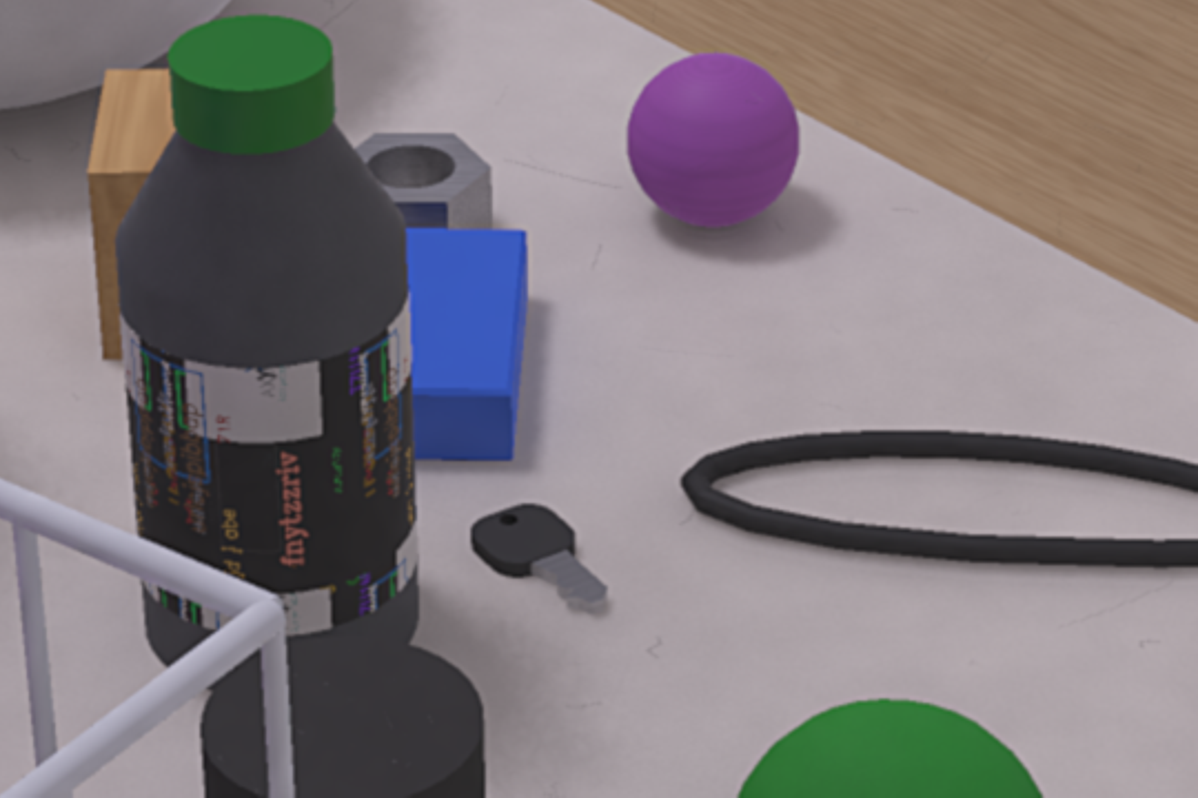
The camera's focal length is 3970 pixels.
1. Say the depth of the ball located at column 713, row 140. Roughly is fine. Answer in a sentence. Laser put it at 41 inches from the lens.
The z-distance from the camera to the ball located at column 713, row 140 is 41 inches.
